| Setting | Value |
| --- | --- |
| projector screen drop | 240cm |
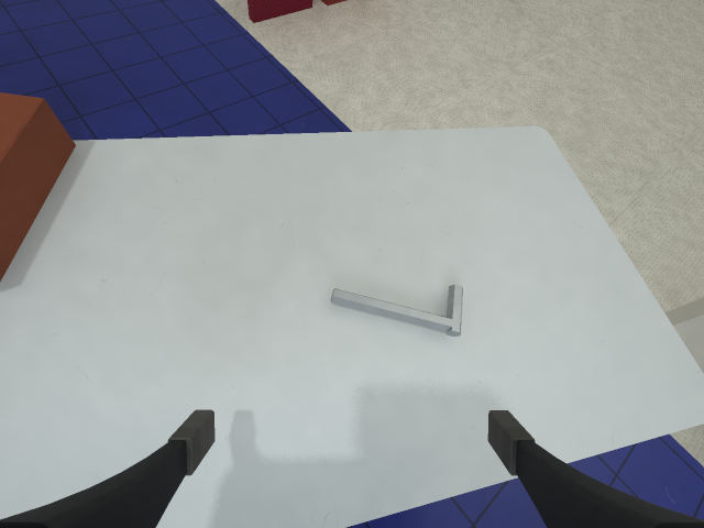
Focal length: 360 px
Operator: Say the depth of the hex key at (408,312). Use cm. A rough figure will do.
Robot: Roughly 20cm from the viewpoint.
